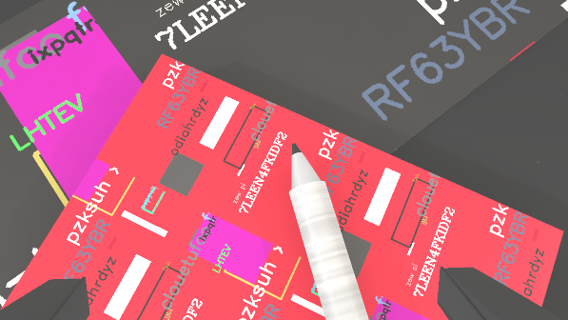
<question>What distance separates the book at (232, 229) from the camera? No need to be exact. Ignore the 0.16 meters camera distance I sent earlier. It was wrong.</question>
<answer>Approximately 0.21 meters.</answer>
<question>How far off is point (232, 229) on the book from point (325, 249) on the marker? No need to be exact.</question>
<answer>Approximately 0.05 meters.</answer>
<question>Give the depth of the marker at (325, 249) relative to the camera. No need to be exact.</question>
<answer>Approximately 0.19 meters.</answer>
